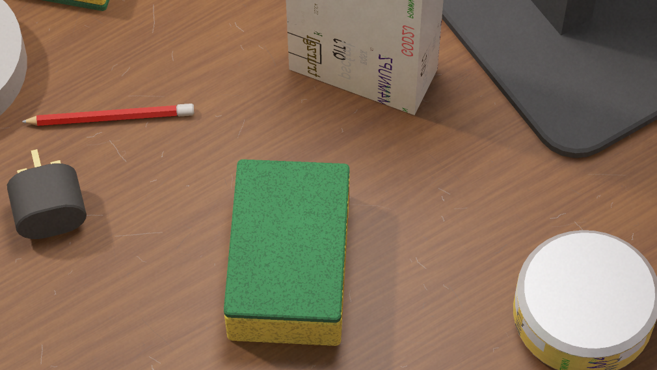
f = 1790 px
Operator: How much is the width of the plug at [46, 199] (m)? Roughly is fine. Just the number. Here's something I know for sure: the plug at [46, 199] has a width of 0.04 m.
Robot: 0.04
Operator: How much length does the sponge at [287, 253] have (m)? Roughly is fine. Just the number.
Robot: 0.1
